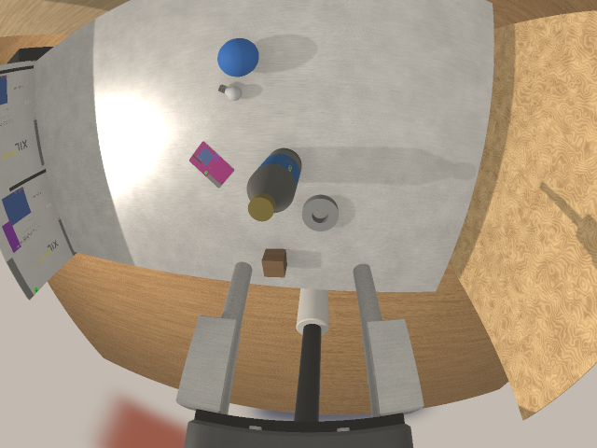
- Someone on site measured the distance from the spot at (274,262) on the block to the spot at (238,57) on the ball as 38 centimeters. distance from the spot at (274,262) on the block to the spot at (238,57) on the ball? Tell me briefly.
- It's 38 centimeters, as stated.
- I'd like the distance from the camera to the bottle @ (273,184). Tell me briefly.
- The camera is 29 centimeters from the bottle @ (273,184).
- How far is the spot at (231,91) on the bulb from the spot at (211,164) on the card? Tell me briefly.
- 15 centimeters
